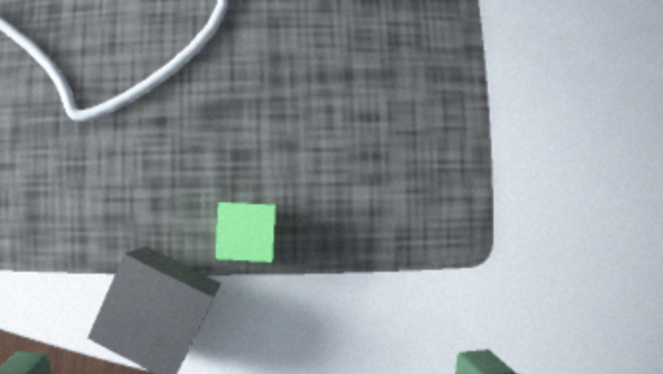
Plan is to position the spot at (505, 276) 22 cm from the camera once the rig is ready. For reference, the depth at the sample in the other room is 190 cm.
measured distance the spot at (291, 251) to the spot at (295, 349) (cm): 5.6
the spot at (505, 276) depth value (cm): 30.6
